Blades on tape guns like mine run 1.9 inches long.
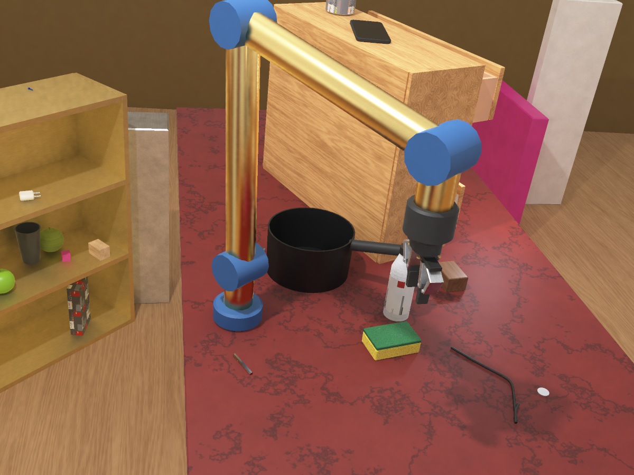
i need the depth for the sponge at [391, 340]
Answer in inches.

about 48 inches

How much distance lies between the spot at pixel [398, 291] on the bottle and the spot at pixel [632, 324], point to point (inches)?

about 67.3 inches

